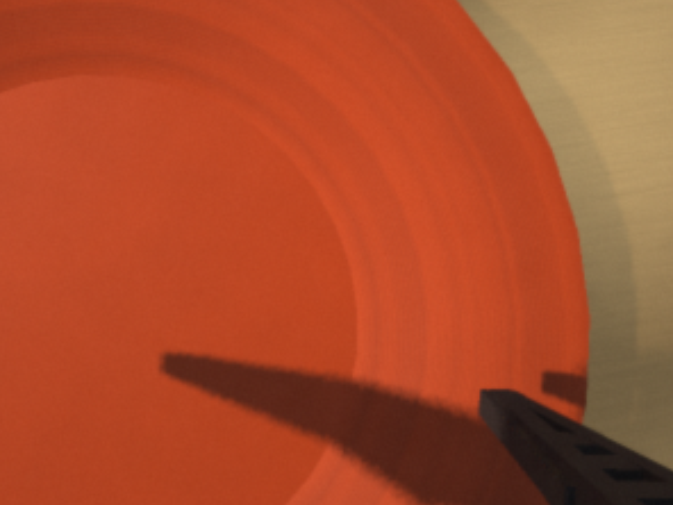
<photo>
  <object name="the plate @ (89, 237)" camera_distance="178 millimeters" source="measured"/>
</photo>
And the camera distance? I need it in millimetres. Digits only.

178

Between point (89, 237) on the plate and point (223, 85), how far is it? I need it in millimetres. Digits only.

59

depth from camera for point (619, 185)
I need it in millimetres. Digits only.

211

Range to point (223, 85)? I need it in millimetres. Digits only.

175

